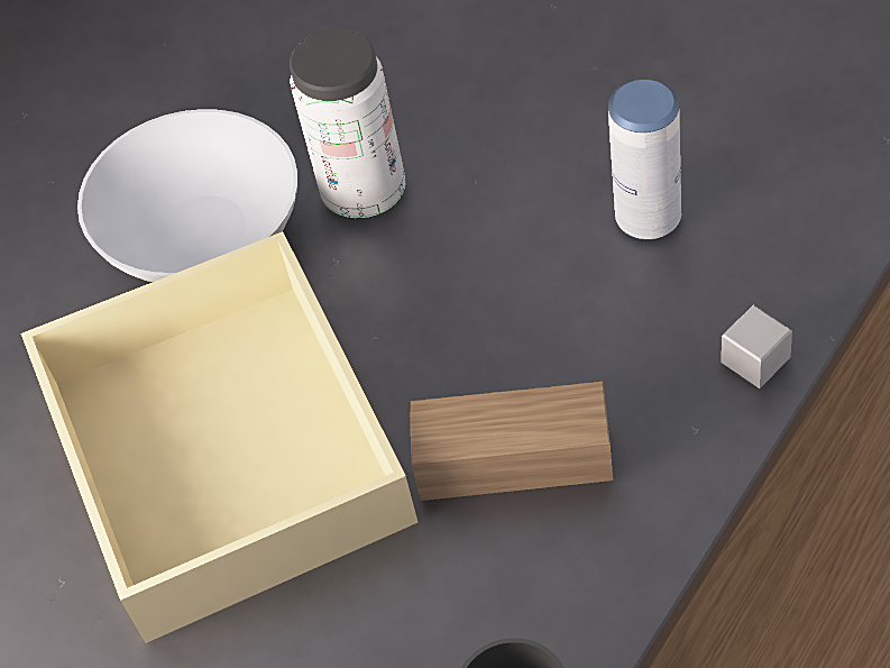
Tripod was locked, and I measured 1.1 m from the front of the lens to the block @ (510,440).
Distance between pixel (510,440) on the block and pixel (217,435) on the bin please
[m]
~0.2 m
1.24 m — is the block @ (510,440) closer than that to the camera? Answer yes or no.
yes
